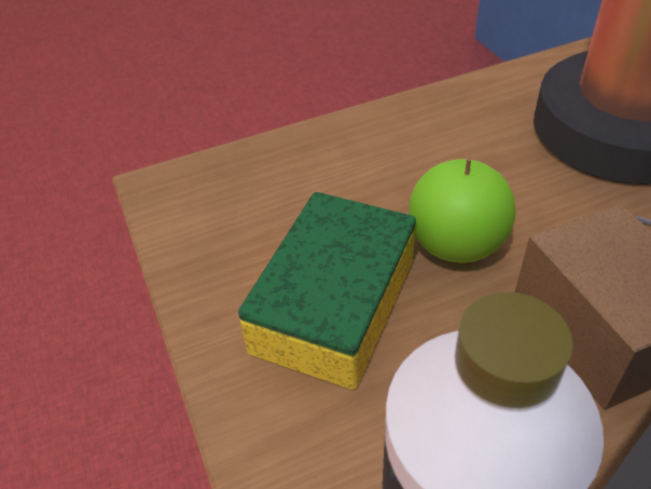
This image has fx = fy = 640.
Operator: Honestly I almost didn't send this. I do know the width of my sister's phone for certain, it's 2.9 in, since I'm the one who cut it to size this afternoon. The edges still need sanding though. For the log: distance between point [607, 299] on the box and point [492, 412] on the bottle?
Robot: 5.8 in.
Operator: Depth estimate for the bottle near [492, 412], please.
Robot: 7 in.
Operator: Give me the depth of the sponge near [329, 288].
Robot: 12.9 in.
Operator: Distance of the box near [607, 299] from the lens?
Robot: 11.7 in.
